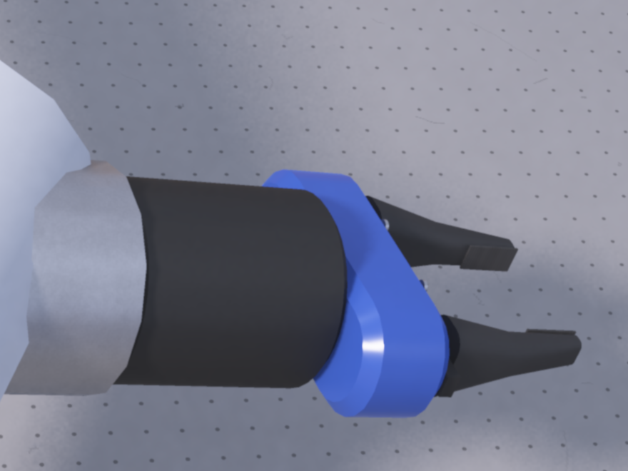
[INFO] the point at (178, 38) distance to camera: 105.3 centimeters.
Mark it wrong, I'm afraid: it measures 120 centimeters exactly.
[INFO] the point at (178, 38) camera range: 120 centimeters.
